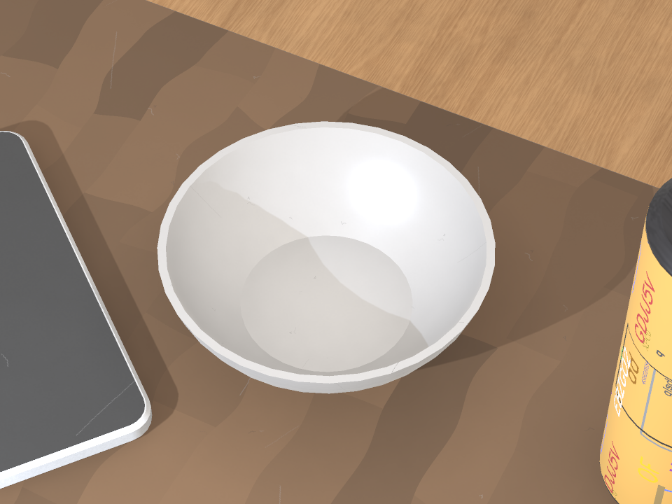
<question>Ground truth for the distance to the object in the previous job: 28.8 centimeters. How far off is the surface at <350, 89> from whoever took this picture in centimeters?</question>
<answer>78.3</answer>
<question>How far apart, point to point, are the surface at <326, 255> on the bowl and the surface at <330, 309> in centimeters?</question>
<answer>2.5</answer>
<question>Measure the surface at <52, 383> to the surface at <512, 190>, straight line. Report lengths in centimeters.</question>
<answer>19.3</answer>
